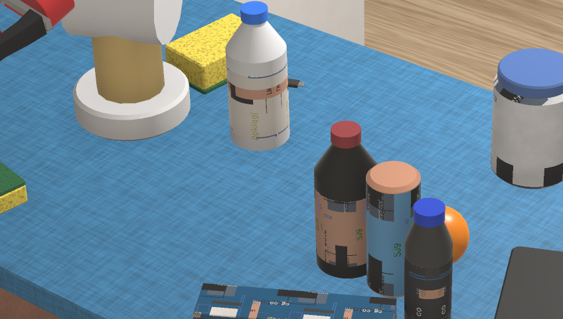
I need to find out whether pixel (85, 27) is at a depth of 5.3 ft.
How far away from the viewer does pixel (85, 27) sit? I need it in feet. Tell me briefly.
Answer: About 6.5 ft.
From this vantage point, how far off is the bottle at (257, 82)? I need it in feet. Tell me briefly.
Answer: Somewhere near 6.4 ft.
